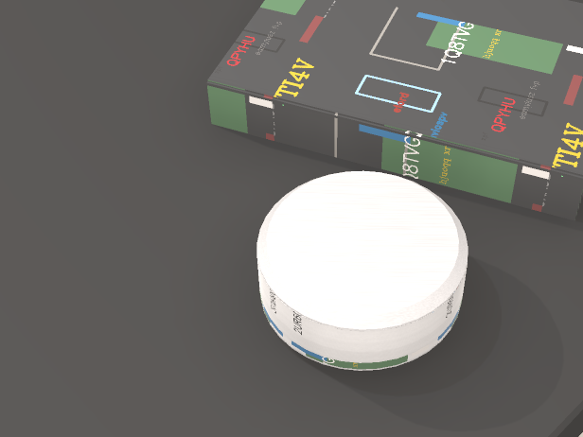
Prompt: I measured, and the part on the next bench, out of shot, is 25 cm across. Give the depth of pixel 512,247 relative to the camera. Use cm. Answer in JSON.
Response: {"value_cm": 45.9}

